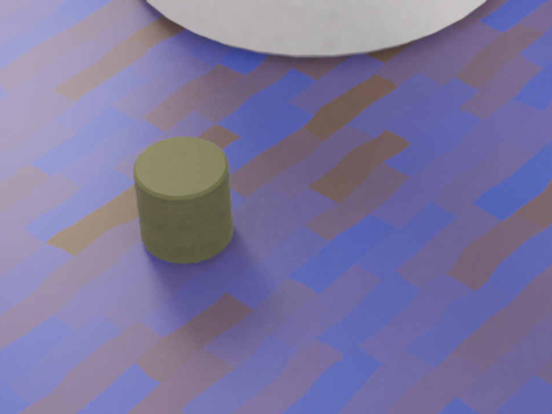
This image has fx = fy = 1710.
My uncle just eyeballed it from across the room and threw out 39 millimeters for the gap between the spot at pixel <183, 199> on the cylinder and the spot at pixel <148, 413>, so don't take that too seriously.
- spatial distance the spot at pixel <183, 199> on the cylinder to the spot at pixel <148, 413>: 63 millimeters
